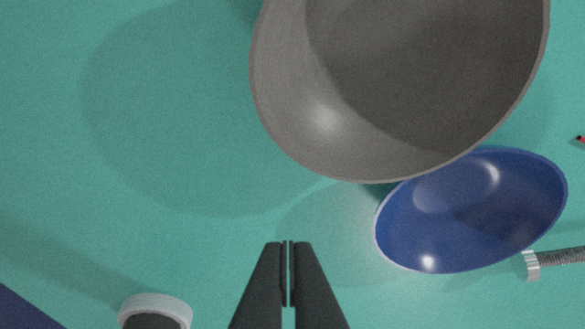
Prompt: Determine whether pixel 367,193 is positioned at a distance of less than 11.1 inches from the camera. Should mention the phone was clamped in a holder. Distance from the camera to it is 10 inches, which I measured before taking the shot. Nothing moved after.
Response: Yes.

